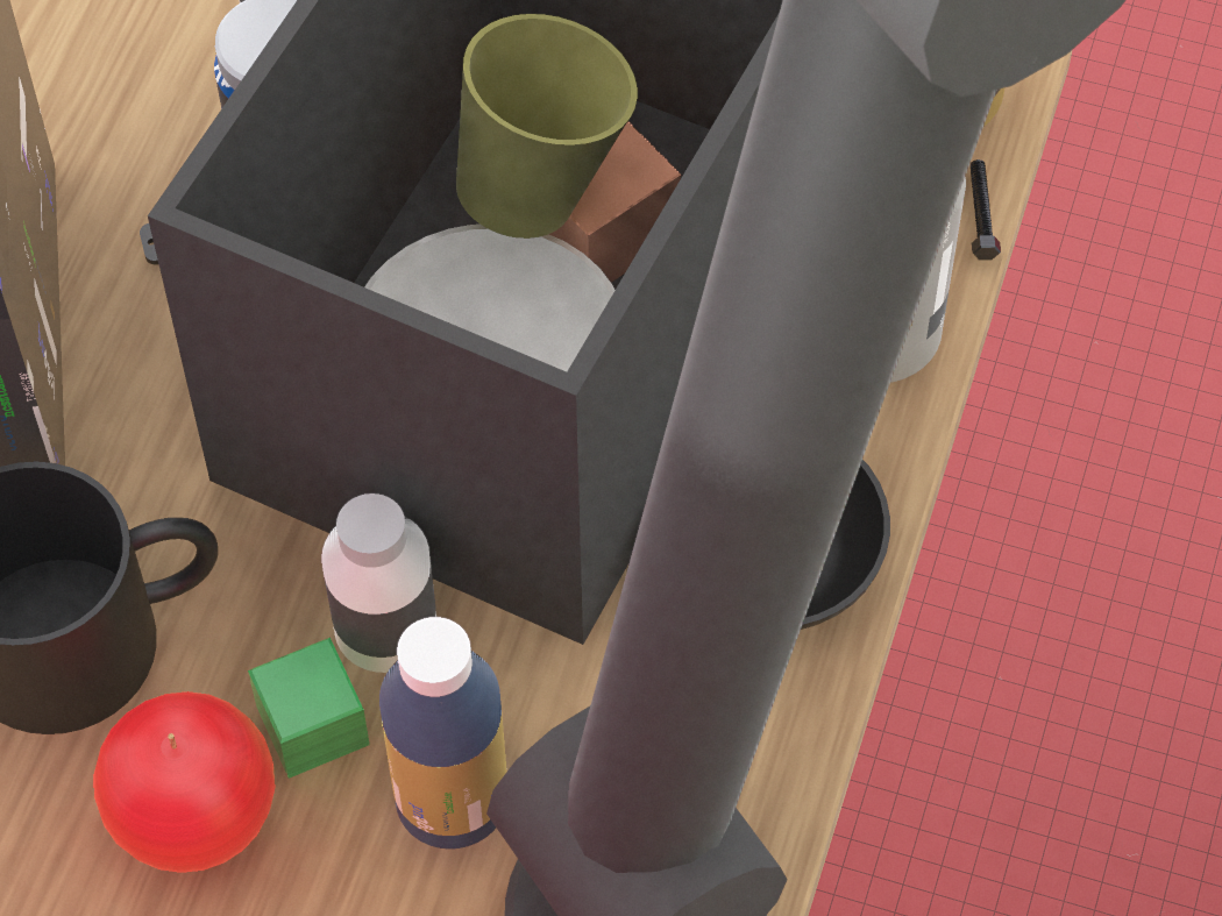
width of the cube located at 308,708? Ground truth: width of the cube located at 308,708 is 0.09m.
0.09m.
